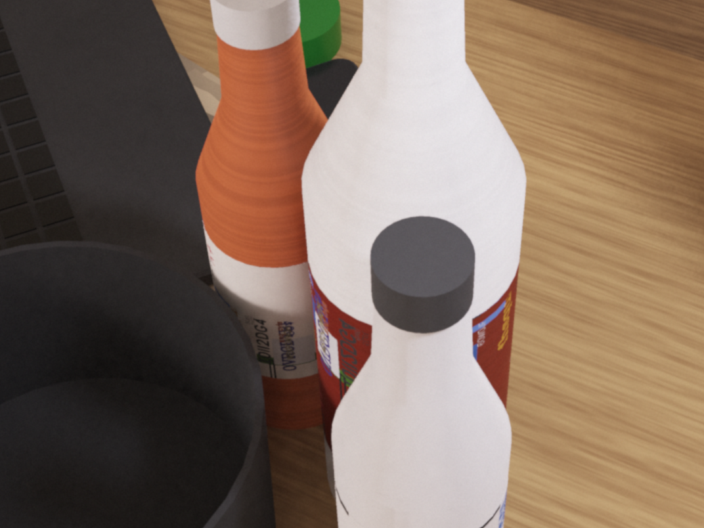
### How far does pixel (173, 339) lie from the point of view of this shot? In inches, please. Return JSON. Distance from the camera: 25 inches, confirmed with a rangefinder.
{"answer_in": 25}

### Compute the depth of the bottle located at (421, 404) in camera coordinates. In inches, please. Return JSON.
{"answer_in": 17.6}

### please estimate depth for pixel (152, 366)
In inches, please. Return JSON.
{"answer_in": 26}

